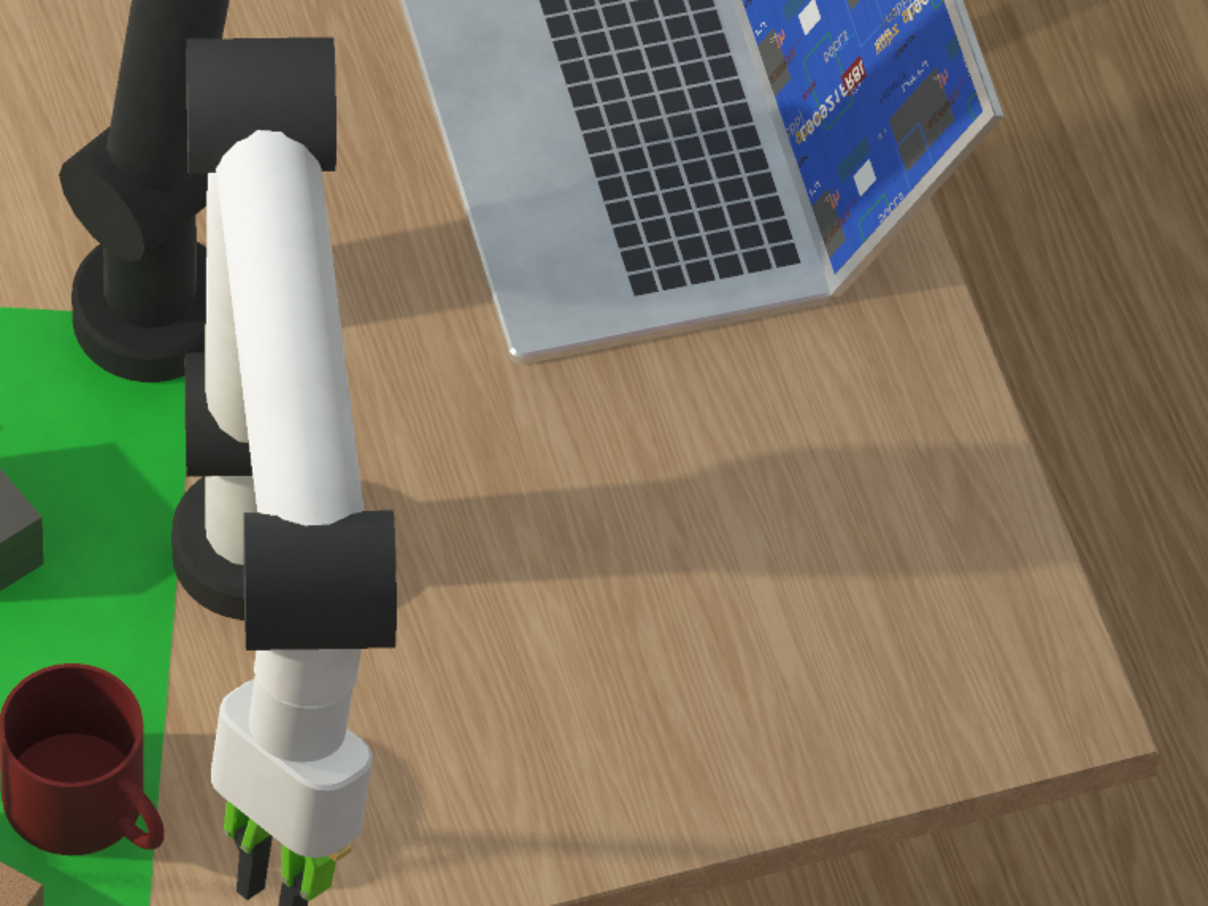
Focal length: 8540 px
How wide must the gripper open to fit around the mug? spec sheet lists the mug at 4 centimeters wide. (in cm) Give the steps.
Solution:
True span: about 4.0 cm (as stated)
Answer: 4.0 cm
